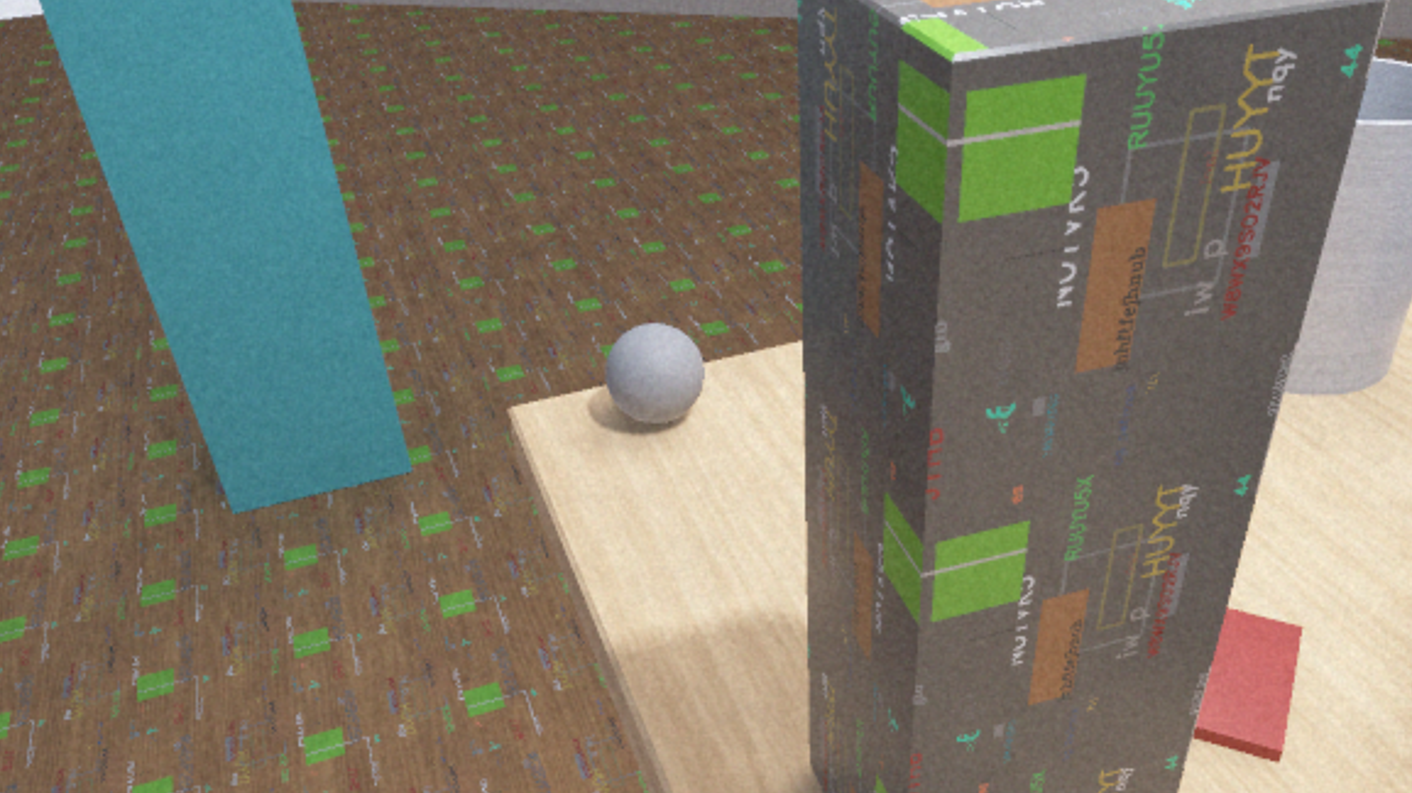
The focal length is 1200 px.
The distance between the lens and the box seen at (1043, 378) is 20.1 cm.
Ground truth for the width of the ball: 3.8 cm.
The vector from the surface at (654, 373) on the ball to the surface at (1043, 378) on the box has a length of 27.6 cm.
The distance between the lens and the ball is 46.1 cm.
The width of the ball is 3.8 cm.
